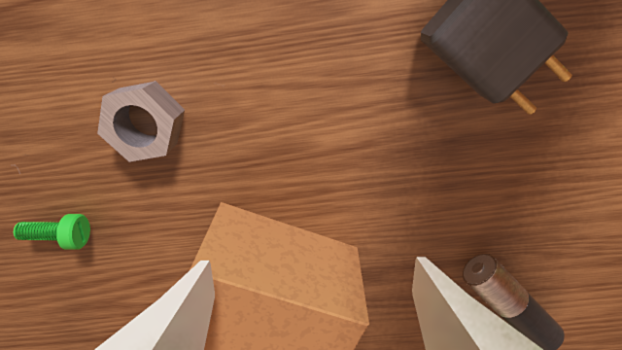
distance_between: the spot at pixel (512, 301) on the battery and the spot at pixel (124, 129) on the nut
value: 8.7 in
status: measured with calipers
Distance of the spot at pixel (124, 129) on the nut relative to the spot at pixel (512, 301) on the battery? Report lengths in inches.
8.7 in.

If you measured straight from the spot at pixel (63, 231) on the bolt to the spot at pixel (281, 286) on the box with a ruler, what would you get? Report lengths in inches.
4.8 in.

